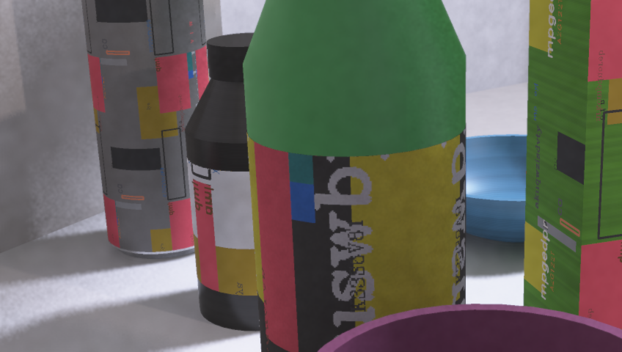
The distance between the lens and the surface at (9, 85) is 47.5 cm.
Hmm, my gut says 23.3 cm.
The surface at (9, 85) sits 47.5 cm from the camera.
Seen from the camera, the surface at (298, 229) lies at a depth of 25 cm.
